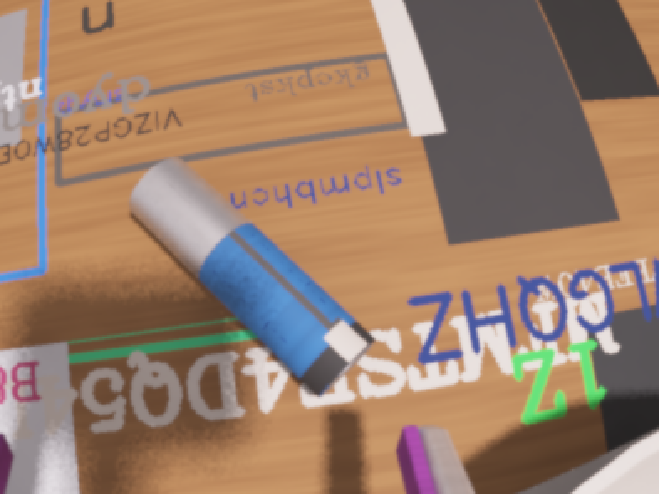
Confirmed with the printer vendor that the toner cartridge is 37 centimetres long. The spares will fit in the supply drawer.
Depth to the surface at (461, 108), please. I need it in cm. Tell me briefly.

Looks like 17 centimetres.

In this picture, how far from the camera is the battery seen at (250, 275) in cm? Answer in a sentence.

It's roughly 13 centimetres from the lens.

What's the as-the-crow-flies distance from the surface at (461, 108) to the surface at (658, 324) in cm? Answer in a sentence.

It's about 8 centimetres.

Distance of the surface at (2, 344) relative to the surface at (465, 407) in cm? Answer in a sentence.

It's about 12 centimetres.

